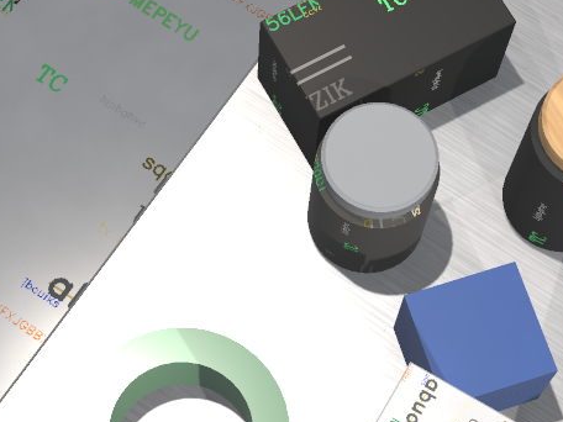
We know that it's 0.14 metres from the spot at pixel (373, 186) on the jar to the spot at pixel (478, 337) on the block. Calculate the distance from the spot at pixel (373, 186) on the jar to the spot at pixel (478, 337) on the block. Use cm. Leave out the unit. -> 14
